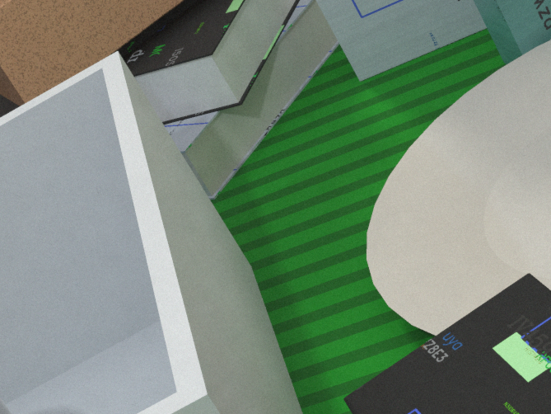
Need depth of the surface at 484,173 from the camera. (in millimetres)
It's about 683 mm away.
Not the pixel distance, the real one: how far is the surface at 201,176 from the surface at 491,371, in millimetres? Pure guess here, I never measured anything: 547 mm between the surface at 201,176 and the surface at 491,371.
Looks like 343 mm.
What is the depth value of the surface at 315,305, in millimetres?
The surface at 315,305 sits about 676 mm away.
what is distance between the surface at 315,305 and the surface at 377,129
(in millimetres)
About 126 mm apart.
